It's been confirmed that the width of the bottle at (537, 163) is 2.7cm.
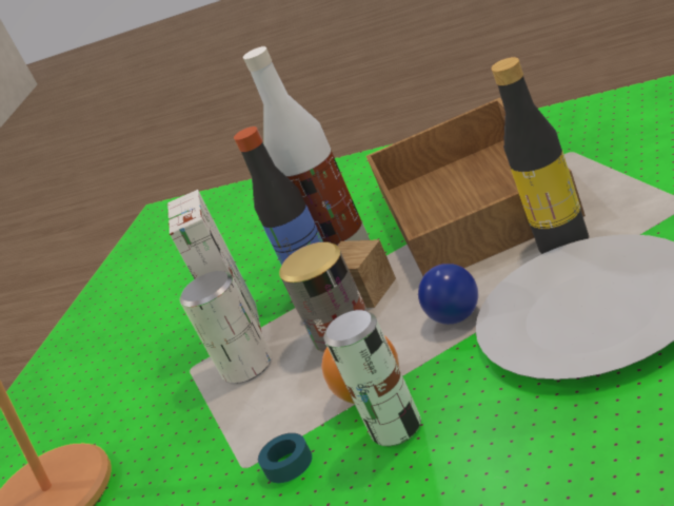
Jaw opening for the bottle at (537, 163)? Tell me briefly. That's given as 2.7cm.
